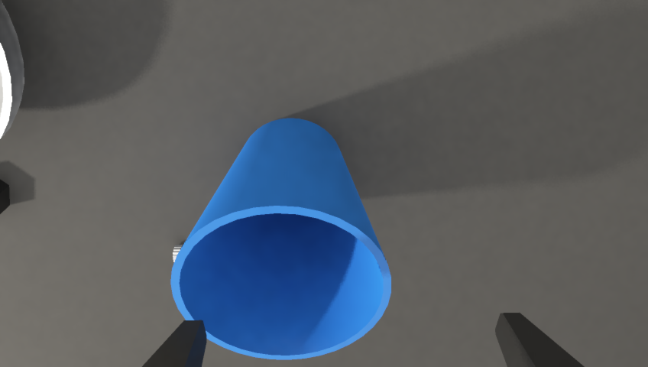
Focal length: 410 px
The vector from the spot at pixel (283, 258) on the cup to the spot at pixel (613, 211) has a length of 208 millimeters.
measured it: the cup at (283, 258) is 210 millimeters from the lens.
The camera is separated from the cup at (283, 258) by 210 millimeters.
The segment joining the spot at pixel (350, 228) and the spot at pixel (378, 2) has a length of 111 millimeters.
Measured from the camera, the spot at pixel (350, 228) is 135 millimeters away.
